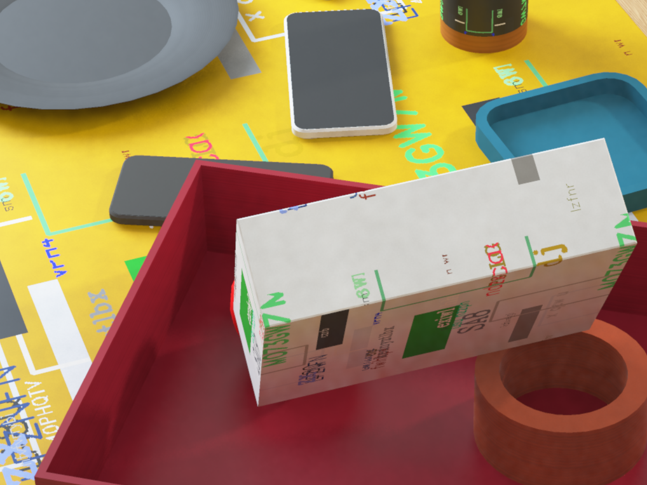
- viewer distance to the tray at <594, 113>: 1.63 metres
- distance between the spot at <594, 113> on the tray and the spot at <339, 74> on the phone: 0.19 metres
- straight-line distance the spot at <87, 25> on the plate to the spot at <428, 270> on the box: 0.61 metres
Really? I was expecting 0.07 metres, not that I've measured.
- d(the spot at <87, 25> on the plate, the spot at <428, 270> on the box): 0.61 metres
